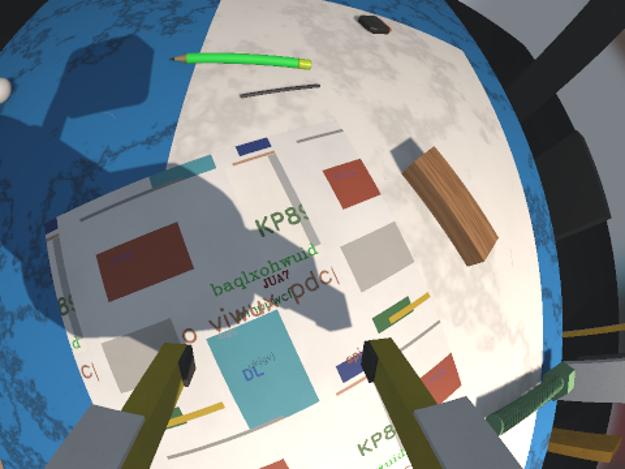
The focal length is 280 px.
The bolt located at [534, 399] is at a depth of 149 millimeters.
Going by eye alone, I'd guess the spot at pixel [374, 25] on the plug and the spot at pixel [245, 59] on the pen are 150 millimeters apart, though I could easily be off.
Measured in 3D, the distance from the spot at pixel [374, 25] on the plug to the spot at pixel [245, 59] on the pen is 164 millimeters.
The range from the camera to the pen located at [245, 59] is 180 millimeters.
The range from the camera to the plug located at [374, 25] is 240 millimeters.
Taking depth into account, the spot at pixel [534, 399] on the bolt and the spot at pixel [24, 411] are 360 millimeters apart.
